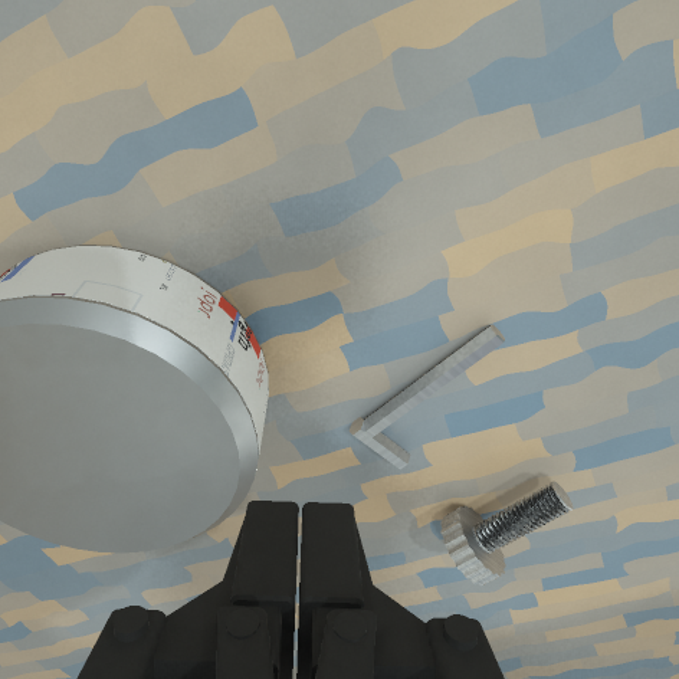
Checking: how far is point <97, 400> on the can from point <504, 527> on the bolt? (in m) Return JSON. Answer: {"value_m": 0.13}
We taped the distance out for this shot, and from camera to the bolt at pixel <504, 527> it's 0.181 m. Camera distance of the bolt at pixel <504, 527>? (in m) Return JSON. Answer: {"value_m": 0.181}
